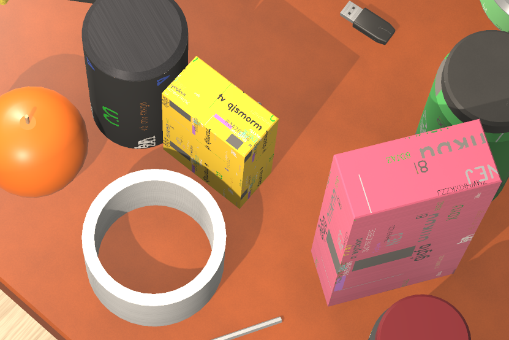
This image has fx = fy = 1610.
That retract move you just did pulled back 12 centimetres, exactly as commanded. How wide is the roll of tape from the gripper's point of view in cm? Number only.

9

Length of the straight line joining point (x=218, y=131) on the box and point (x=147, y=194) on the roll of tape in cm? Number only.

8.9

